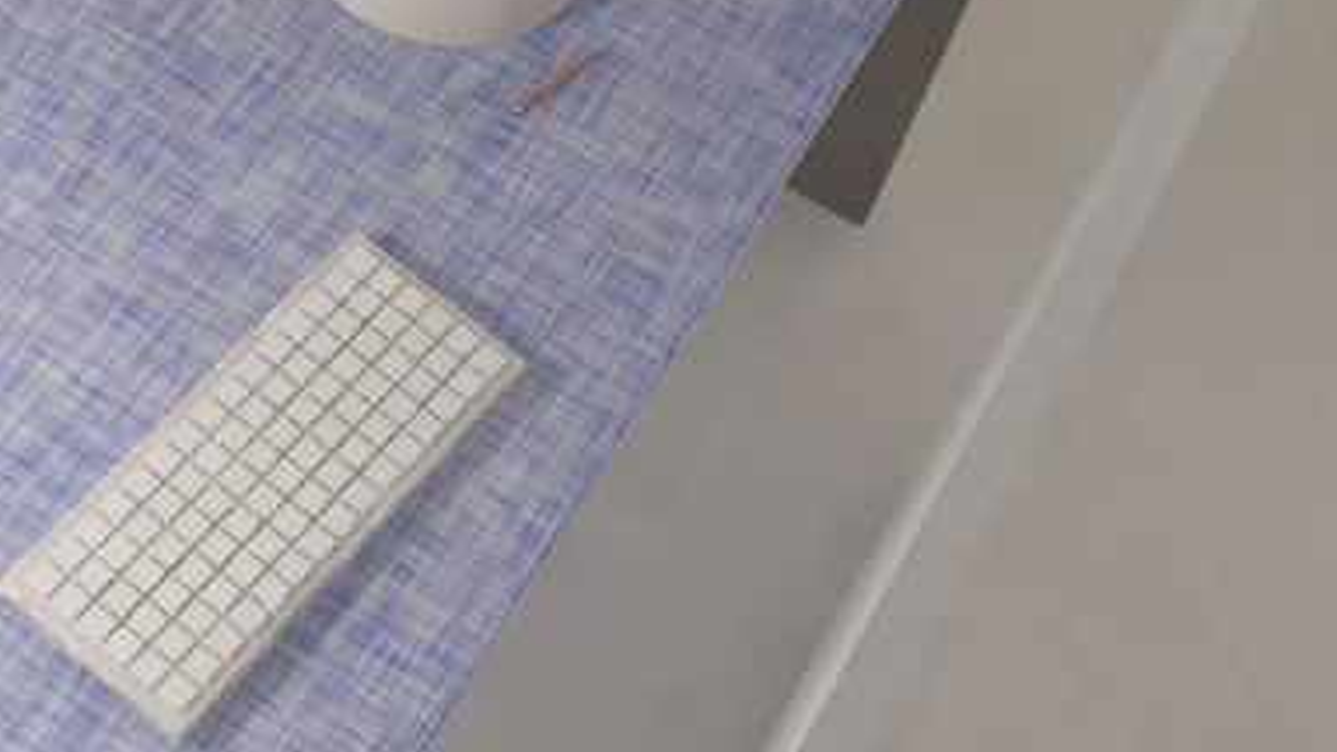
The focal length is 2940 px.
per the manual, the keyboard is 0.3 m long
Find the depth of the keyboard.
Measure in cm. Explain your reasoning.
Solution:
Physical span: about 30.0 cm, as given
Edge pixels: (86, 667), (436, 290)
Span in pixels = sqrt((436 - 86)^2 + (667 - 290)^2) = 514 px
Distance = focal length * physical span / span in pixels = 2940 * 30.0 / 514 = 171.6 cm
